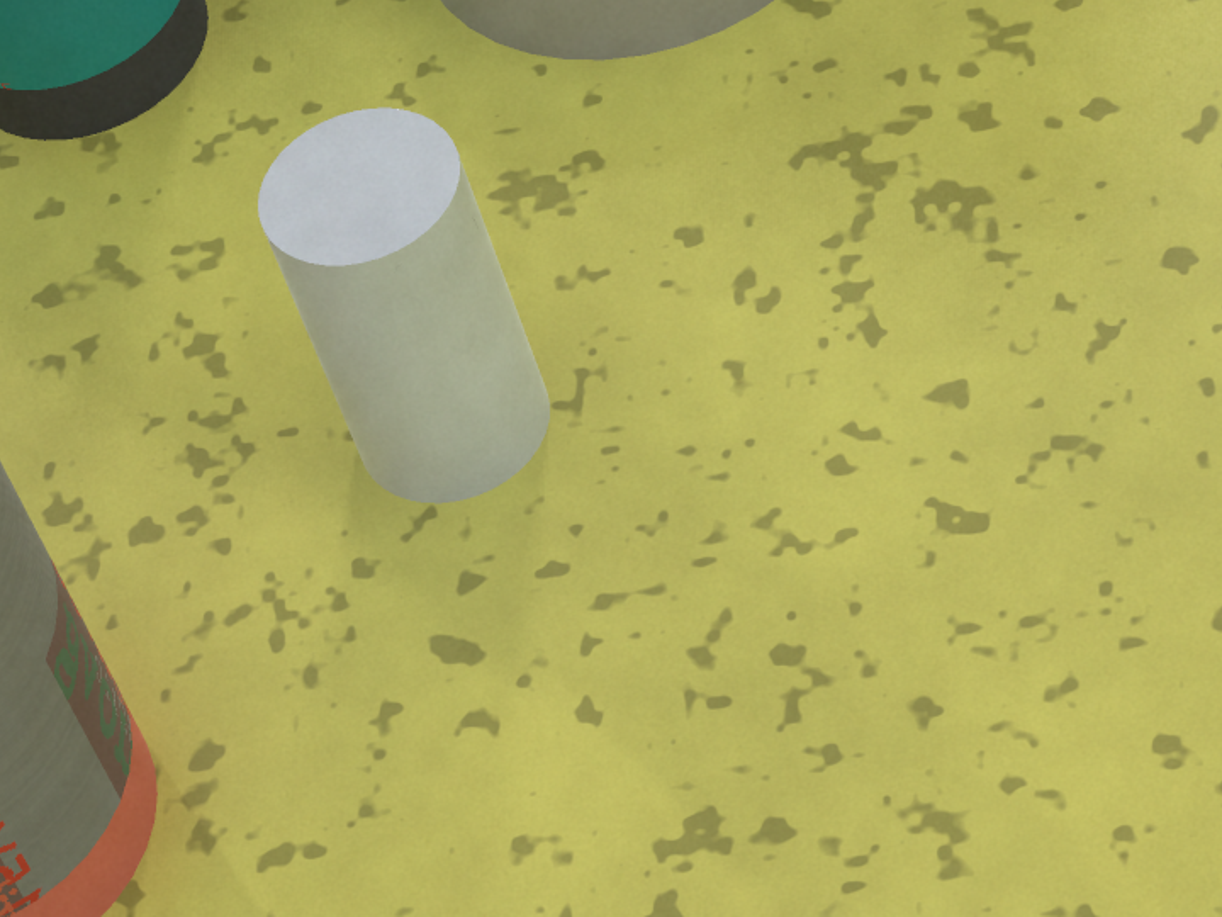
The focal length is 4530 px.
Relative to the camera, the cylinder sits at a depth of 779 millimetres.
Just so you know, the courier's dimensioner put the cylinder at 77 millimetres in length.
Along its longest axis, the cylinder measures 77 millimetres.
